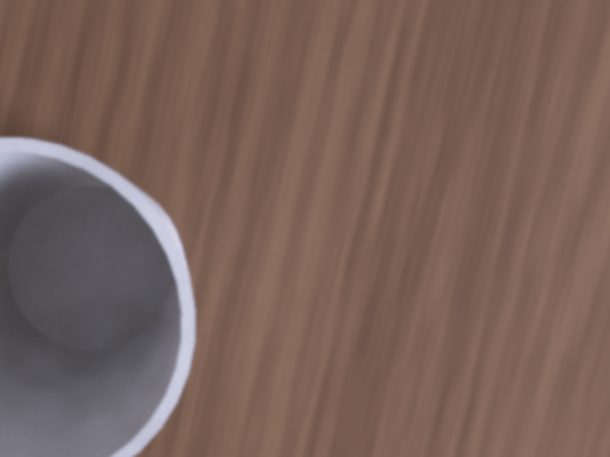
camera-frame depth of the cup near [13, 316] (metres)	0.27
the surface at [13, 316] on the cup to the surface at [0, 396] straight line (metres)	0.04
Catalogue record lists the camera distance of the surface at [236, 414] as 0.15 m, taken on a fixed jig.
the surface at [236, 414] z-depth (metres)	0.15
